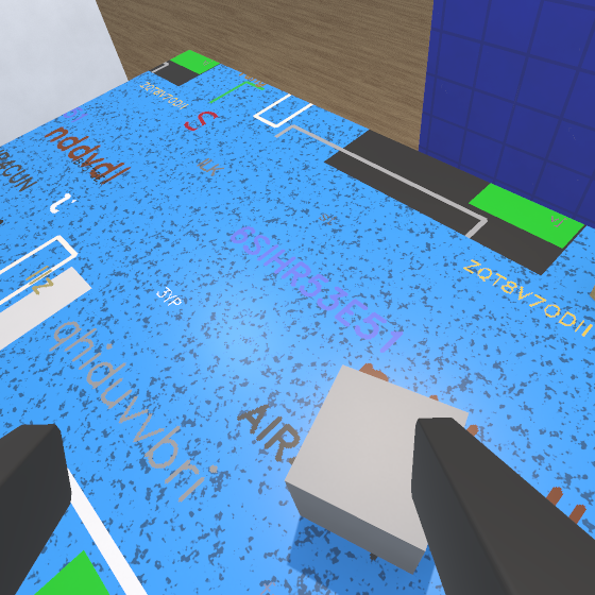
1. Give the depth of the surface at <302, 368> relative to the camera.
0.188 m
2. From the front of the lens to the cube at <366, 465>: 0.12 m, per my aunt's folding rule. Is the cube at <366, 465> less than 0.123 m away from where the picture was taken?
yes
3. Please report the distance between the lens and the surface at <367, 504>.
0.114 m
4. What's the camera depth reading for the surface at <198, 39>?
2.082 m
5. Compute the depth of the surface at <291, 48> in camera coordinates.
1.929 m
